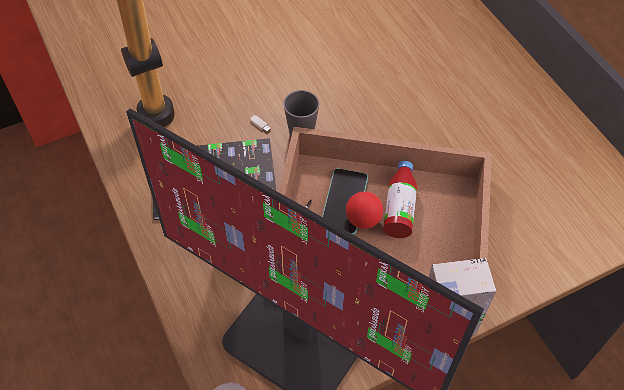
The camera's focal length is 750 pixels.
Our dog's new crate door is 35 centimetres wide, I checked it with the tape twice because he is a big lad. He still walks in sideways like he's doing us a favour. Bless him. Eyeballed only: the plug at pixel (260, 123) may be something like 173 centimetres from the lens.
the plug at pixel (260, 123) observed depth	160 centimetres.
